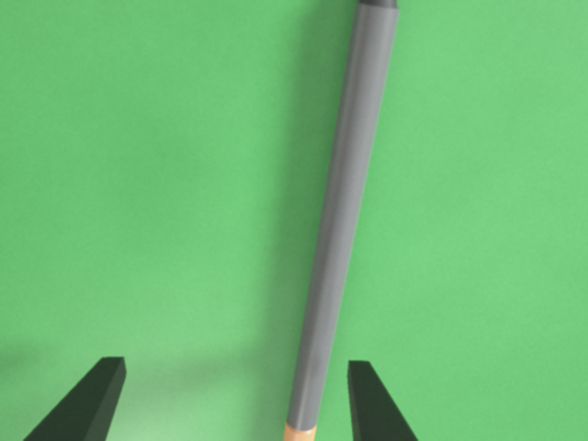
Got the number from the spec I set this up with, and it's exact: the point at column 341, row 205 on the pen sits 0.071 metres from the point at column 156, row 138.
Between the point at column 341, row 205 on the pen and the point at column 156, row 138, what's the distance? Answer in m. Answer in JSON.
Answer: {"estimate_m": 0.071}
